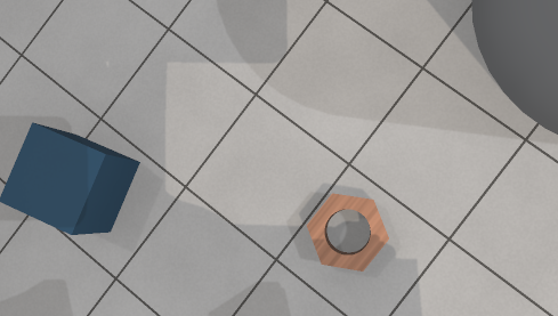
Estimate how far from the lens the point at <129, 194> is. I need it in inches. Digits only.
6.6
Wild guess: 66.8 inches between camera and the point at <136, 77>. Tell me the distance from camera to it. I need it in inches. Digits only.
6.8
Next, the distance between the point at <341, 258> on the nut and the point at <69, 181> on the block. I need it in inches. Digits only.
2.9
